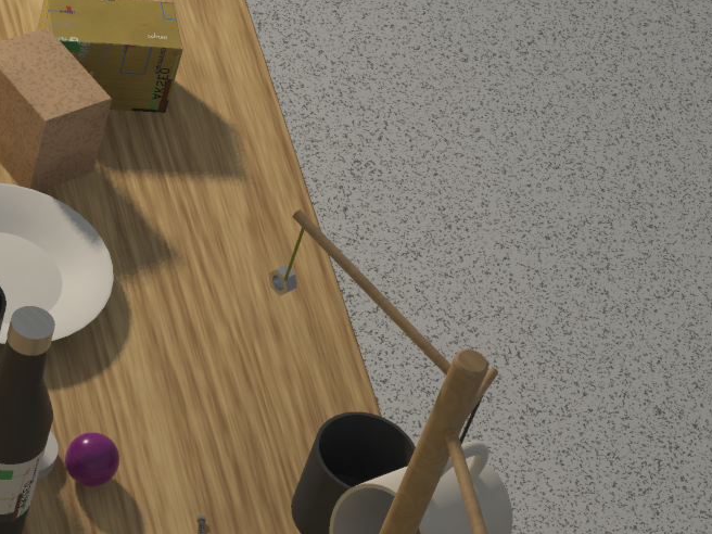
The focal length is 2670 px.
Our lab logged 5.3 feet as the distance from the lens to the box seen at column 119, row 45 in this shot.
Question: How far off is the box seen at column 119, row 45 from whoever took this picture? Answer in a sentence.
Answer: The range from the camera to the box seen at column 119, row 45 is 5.3 feet.

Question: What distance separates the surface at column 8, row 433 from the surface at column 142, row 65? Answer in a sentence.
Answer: The Euclidean distance from the surface at column 8, row 433 to the surface at column 142, row 65 measures 1.2 feet.

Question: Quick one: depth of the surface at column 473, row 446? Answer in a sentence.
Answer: The distance between the lens and the surface at column 473, row 446 is 4.1 feet.

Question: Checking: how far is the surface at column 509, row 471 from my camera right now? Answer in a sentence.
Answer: In camera coordinates, the surface at column 509, row 471 has a depth of 8 feet.

